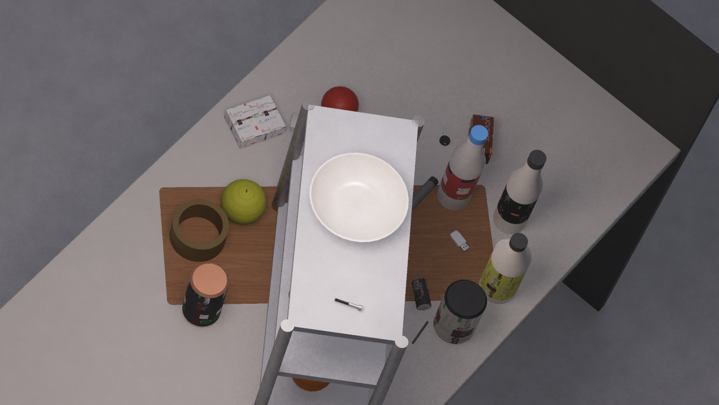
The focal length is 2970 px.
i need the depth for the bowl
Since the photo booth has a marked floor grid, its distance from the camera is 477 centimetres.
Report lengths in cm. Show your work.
Distance from the camera = 477.0 cm (from the question)
There's nothing to calculate: the depth is 477.0 cm.
